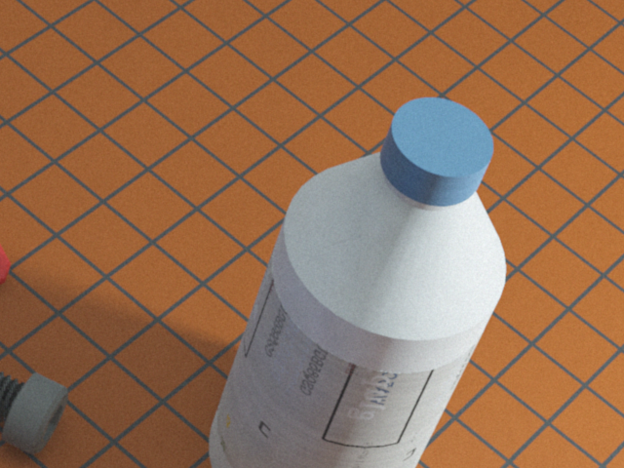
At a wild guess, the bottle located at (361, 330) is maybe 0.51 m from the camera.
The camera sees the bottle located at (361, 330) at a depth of 0.6 m.
